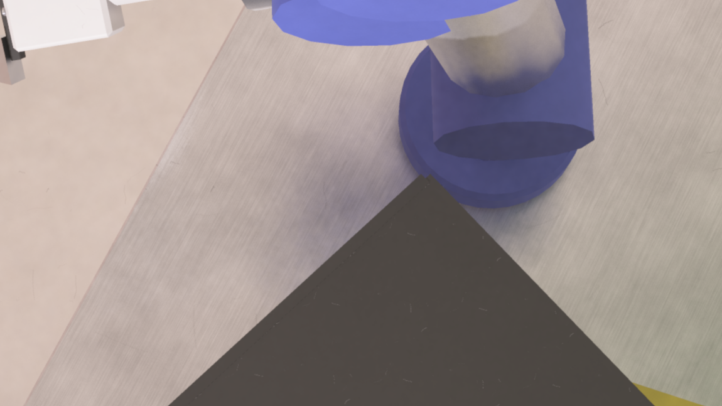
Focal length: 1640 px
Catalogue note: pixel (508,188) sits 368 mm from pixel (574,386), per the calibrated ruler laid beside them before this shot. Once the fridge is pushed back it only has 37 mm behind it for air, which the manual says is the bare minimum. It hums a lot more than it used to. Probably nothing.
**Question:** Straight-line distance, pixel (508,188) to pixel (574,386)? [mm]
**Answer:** 368 mm

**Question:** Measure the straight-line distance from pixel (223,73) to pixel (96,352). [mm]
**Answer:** 223 mm

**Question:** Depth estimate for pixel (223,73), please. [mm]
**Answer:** 1207 mm

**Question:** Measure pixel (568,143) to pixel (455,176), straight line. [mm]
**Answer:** 132 mm

